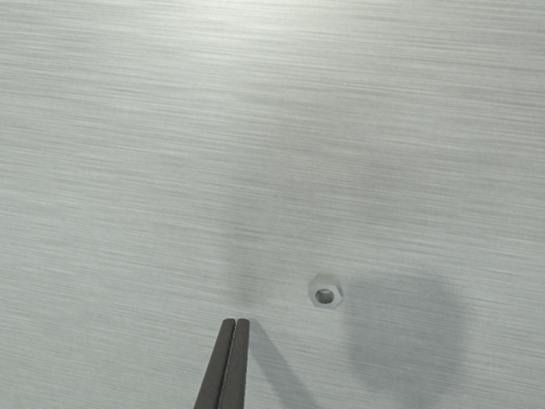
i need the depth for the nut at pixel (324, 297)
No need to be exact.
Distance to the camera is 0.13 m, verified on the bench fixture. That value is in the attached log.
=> 0.13 m
